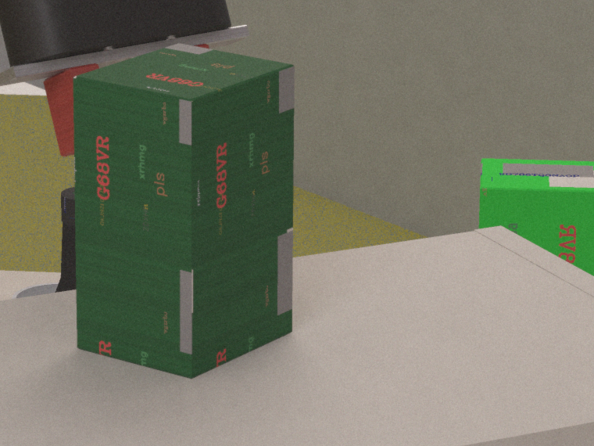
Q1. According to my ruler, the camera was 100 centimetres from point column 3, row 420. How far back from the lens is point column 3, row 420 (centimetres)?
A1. 100 centimetres

